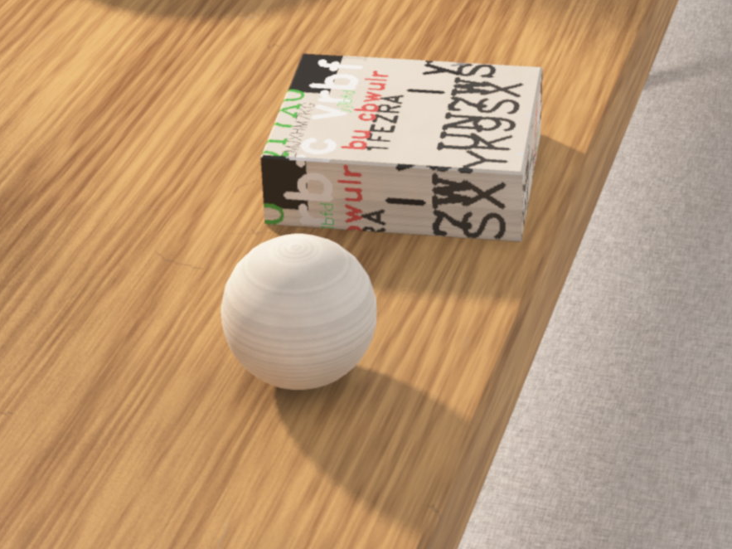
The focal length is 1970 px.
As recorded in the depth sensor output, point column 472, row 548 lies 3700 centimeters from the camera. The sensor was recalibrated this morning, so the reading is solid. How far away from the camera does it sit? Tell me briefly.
About 172.9 centimeters, going by the photo. Is 3700 centimeters a typo?
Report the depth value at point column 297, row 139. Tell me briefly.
61.3 centimeters or so.
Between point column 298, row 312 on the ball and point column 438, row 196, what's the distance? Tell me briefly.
My estimate is 9.6 centimeters.
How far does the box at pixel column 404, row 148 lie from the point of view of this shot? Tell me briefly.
The box at pixel column 404, row 148 sits about 60.7 centimeters away.
